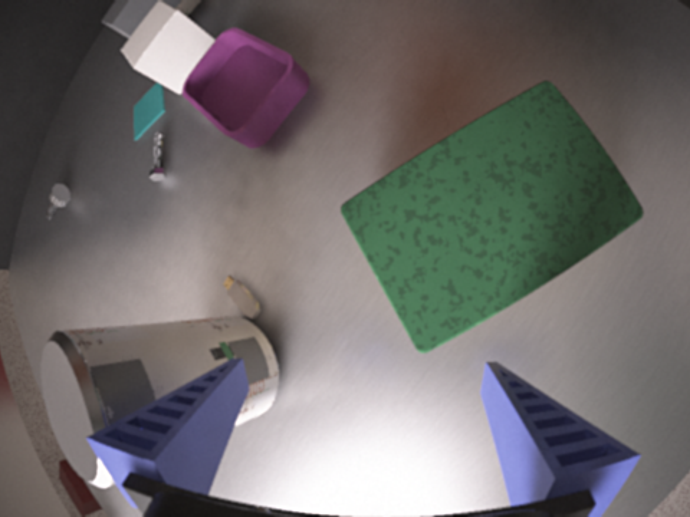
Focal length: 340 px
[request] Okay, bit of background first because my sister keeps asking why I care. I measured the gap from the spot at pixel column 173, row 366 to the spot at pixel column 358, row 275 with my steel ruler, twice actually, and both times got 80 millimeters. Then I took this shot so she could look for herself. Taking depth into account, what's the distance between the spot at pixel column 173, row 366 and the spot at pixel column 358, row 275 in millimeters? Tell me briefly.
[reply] The answer is 80 millimeters.
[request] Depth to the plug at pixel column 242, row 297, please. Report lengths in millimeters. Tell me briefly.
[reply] Depth: 158 millimeters.
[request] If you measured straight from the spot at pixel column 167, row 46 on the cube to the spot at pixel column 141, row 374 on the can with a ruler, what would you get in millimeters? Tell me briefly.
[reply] 188 millimeters
